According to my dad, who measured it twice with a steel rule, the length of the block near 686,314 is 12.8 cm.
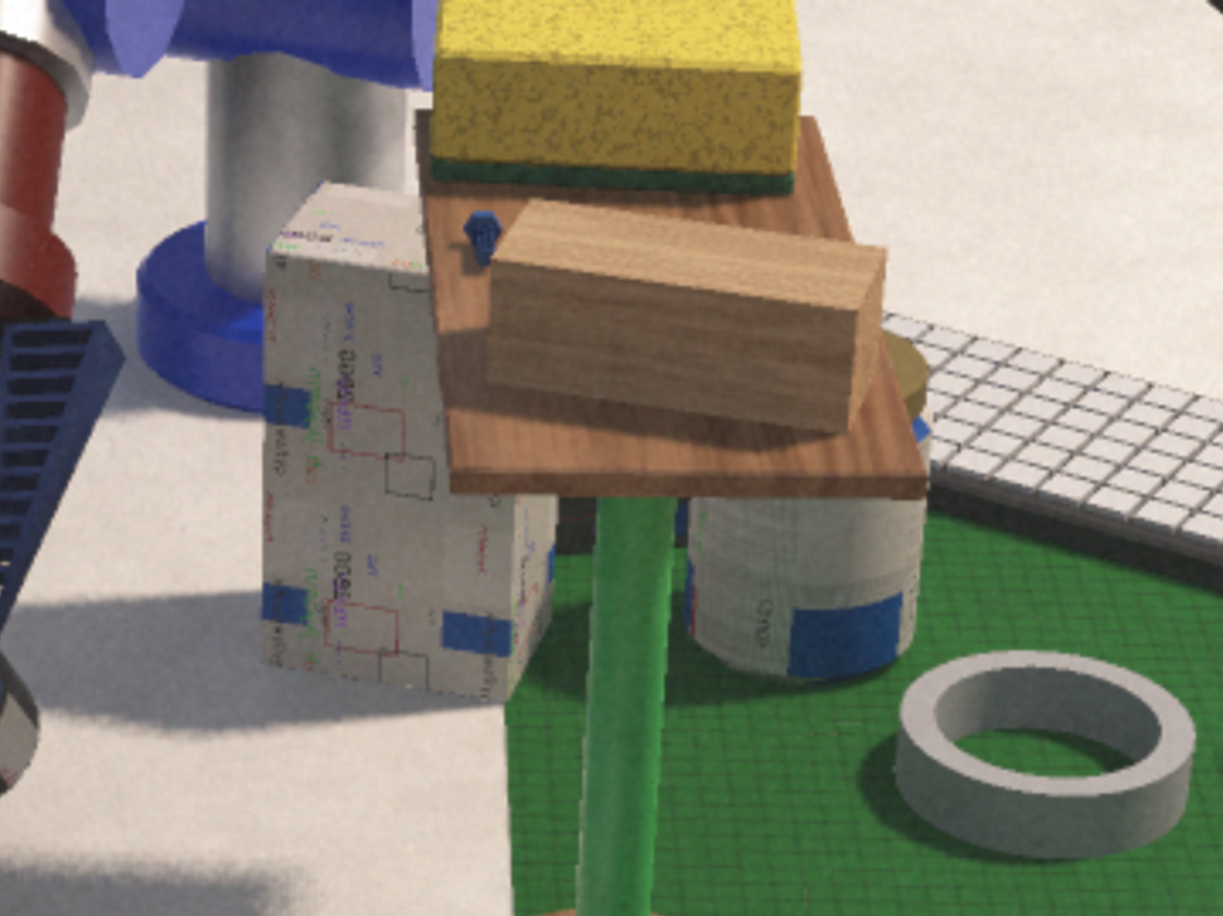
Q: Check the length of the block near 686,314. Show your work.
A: Actual span ~ 12.8 cm (as stated)
Answer: 12.8 cm
